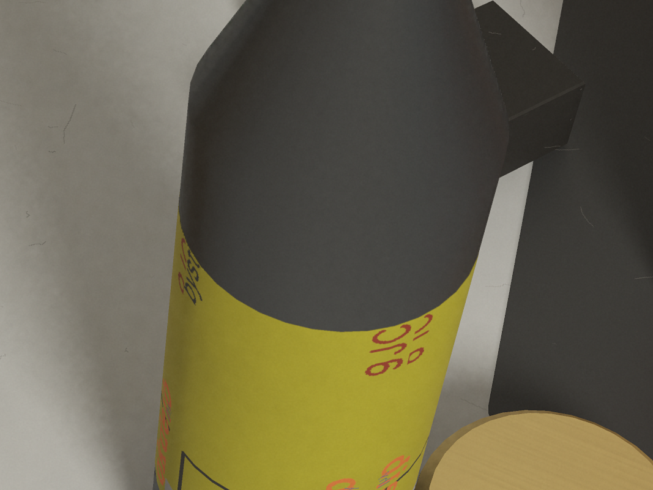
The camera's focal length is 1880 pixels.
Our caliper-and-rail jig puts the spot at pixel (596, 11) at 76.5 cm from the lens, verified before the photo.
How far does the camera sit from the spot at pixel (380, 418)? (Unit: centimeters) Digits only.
47.7

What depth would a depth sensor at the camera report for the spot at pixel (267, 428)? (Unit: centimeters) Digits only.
47.6

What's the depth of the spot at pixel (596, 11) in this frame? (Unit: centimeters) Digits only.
76.5

